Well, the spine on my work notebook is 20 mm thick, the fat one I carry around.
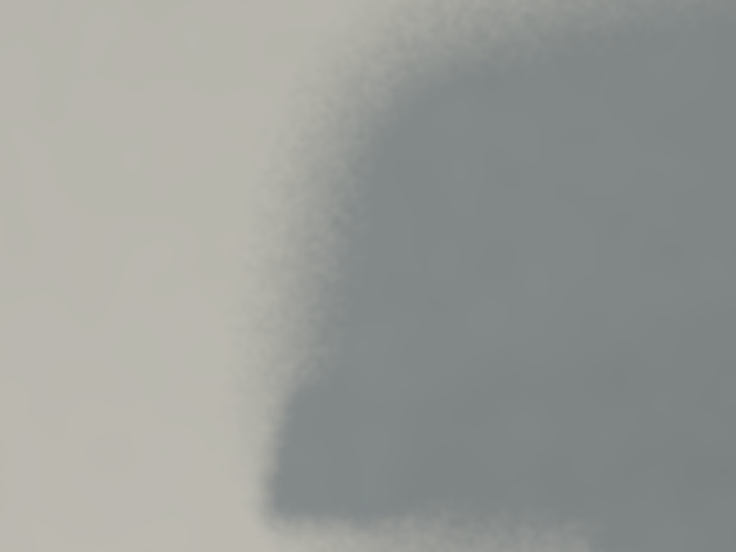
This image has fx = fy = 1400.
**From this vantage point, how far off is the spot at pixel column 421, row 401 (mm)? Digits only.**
110

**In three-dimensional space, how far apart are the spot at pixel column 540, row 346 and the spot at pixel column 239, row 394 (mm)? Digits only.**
24

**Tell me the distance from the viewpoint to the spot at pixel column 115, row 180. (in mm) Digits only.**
117

